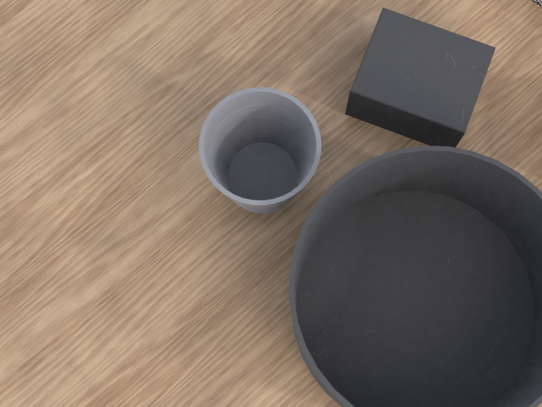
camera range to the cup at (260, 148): 0.643 m
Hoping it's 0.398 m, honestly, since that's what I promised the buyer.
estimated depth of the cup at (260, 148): 0.643 m
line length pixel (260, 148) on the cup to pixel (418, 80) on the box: 0.119 m
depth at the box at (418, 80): 0.605 m
